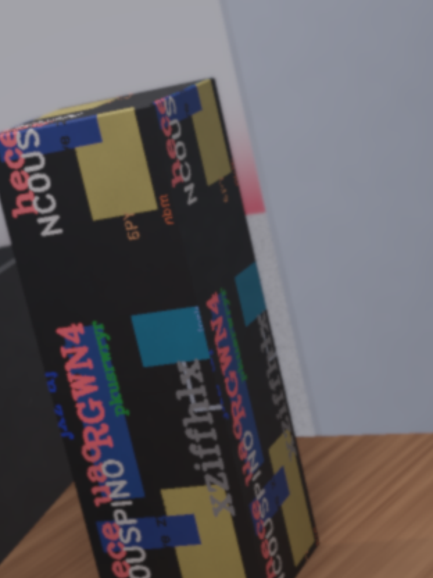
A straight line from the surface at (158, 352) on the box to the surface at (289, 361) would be 3012 mm long.
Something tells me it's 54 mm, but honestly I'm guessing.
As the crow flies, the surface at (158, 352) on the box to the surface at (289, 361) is 3012 mm.
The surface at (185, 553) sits 613 mm from the camera.
